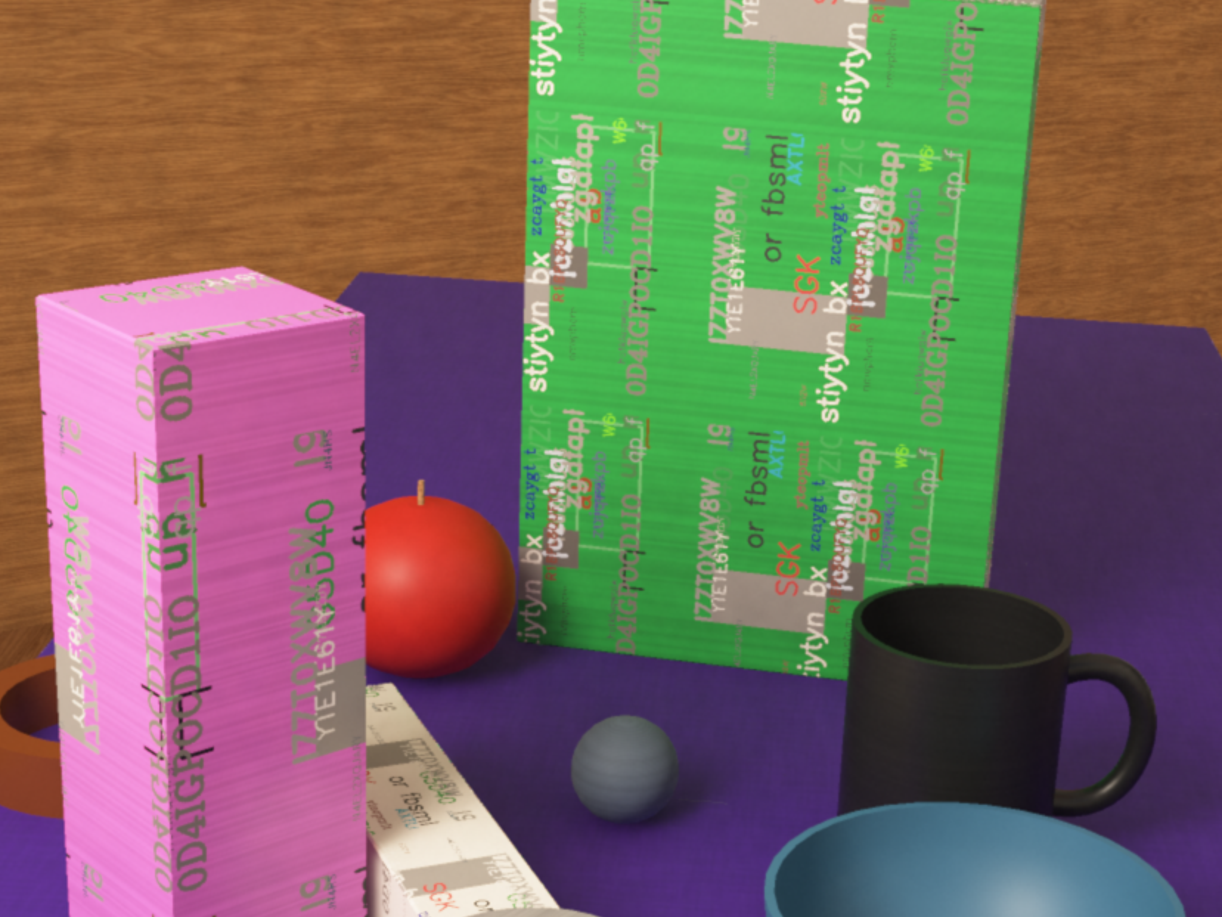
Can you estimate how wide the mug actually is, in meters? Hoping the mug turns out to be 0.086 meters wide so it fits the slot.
Roughly 0.113 meters
